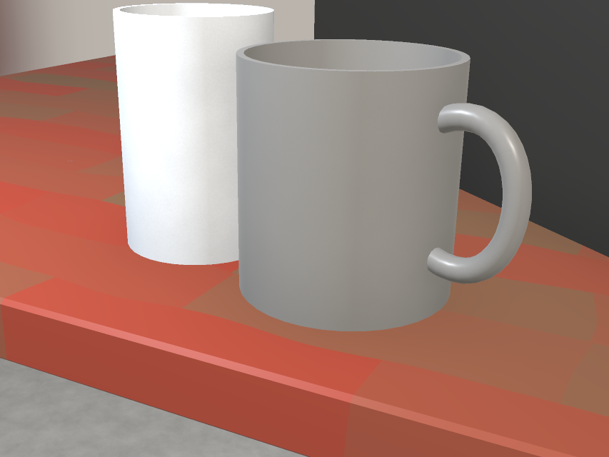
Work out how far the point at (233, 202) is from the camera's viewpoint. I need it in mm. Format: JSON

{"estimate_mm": 359}

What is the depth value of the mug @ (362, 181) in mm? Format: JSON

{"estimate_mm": 284}

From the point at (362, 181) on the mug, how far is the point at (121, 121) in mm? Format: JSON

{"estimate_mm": 134}

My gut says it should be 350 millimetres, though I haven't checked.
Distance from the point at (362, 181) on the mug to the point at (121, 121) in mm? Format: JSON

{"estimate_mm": 134}

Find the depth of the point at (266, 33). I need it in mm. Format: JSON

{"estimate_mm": 349}

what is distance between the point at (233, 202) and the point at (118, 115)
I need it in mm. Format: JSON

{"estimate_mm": 340}

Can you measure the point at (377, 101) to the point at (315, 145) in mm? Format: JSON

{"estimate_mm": 27}

